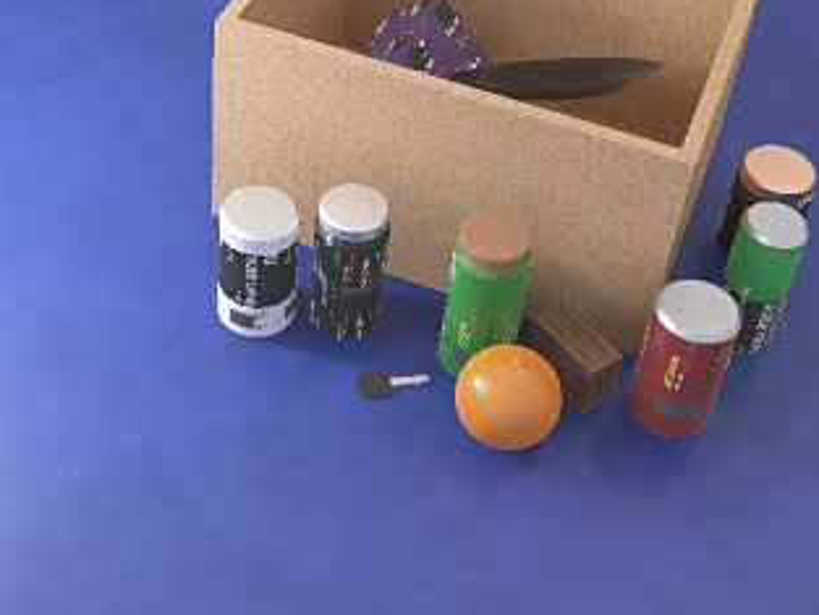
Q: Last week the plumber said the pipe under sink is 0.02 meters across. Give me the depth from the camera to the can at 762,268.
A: 1.27 meters
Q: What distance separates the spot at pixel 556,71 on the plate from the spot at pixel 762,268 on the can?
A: 0.29 meters
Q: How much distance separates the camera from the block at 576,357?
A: 1.26 meters
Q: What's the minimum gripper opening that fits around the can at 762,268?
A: 0.05 meters
